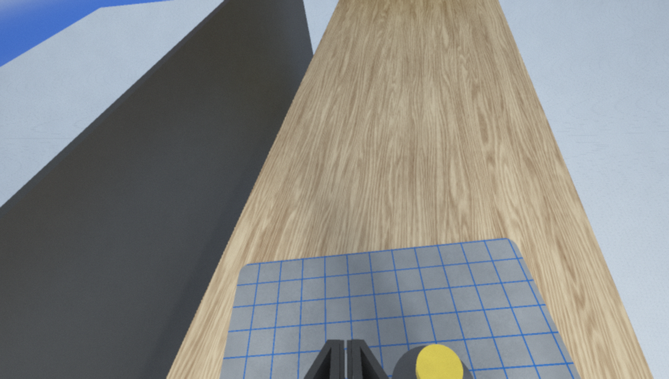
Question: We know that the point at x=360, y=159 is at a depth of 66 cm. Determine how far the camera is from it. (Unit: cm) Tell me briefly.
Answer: 66 cm from the camera.

